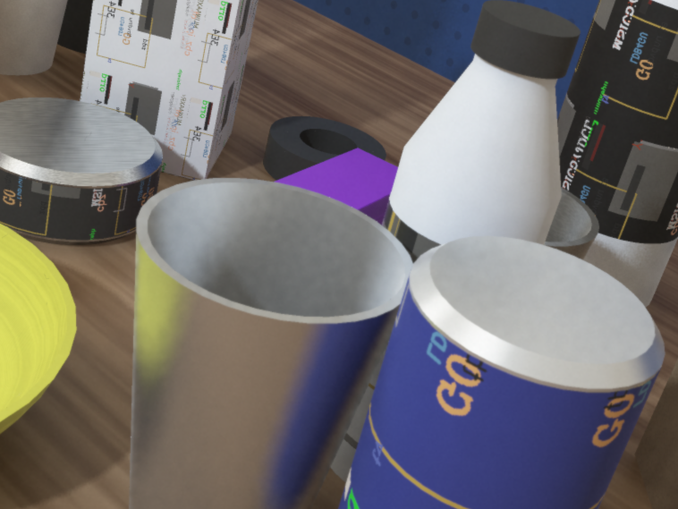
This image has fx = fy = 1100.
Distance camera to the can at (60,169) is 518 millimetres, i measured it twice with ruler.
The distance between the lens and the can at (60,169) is 518 millimetres.
